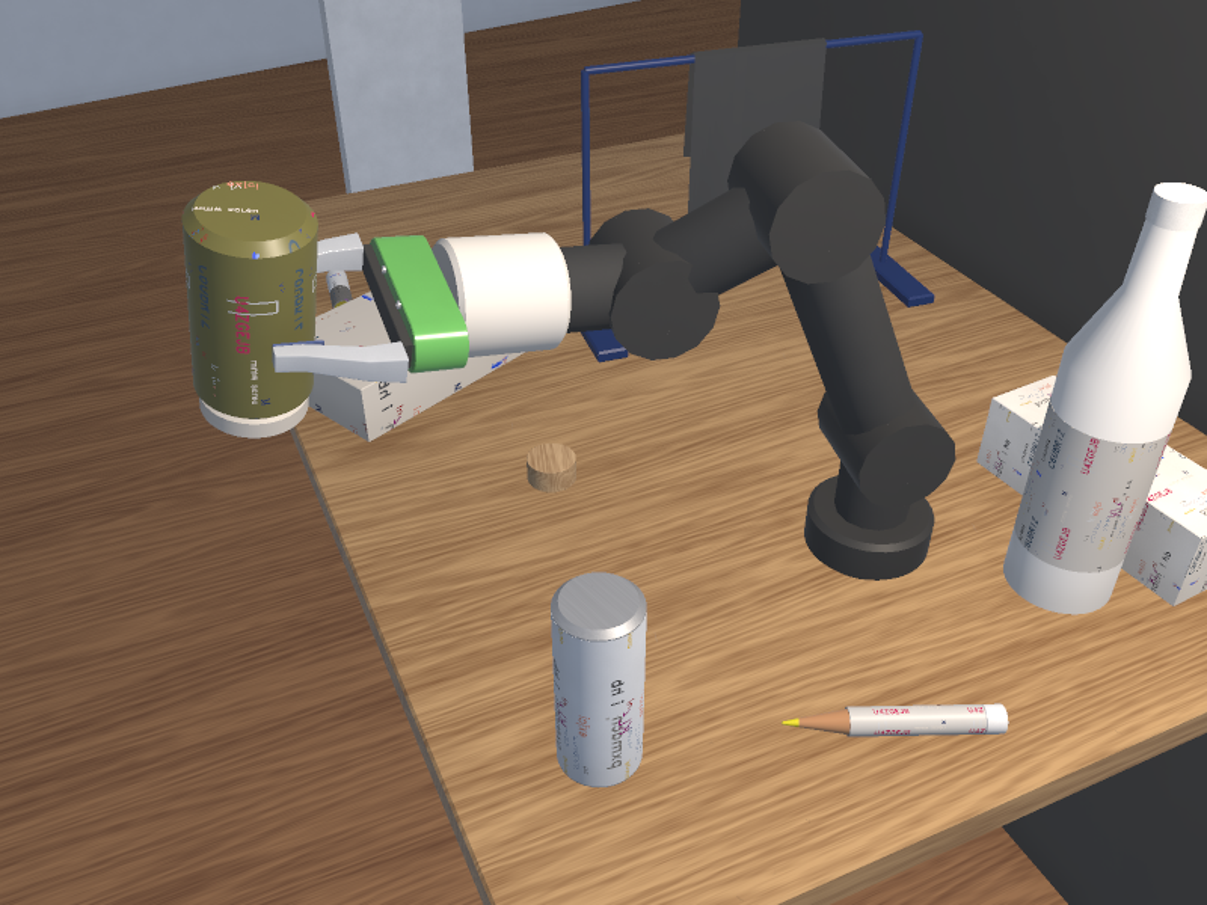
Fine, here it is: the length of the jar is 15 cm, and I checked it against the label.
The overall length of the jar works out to 15 cm.
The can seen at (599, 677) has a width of 5 cm.
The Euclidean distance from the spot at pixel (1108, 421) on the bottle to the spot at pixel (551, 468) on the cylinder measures 42 cm.
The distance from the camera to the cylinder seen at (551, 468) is 93 cm.
